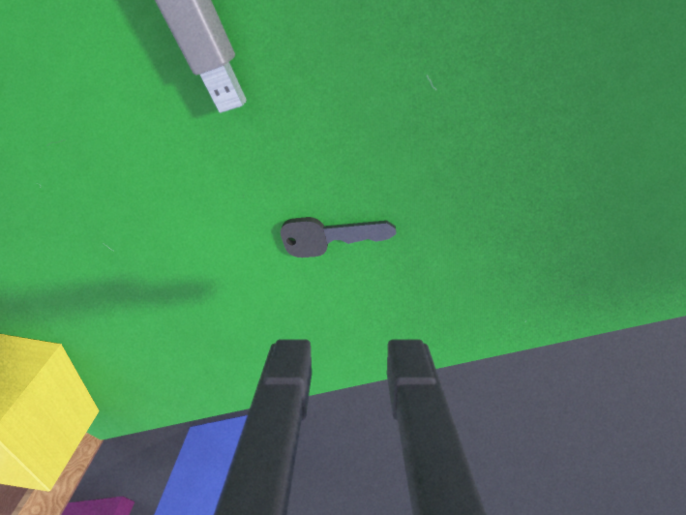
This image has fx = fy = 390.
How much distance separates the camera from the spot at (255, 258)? 17.1 centimetres.
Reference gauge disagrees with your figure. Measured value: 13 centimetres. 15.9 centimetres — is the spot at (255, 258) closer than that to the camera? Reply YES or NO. YES.
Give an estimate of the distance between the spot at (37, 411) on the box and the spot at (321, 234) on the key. 15.3 centimetres.
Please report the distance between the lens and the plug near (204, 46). 8.1 centimetres.
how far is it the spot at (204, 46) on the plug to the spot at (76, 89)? 4.2 centimetres.
